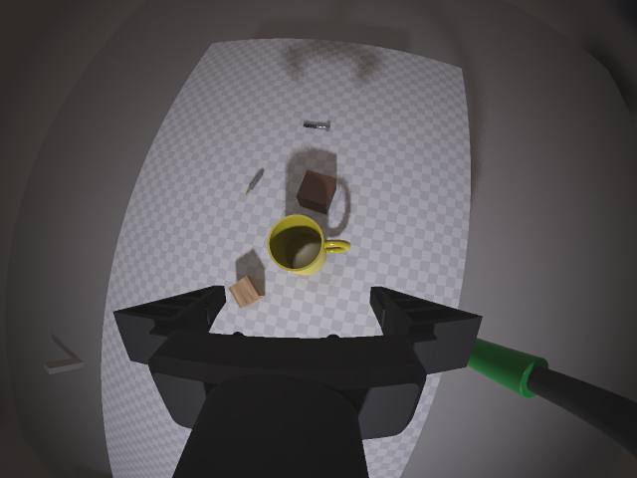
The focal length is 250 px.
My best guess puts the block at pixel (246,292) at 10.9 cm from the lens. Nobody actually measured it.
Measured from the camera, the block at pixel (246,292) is 37.9 cm away.
